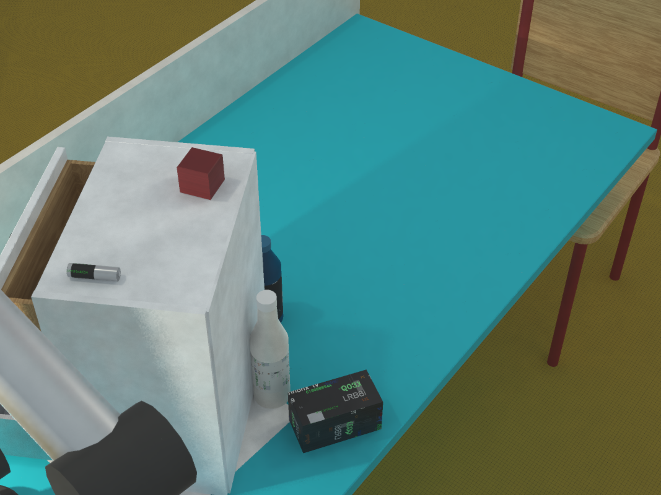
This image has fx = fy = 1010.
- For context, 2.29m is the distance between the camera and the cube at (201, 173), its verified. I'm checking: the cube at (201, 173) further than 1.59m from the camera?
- yes
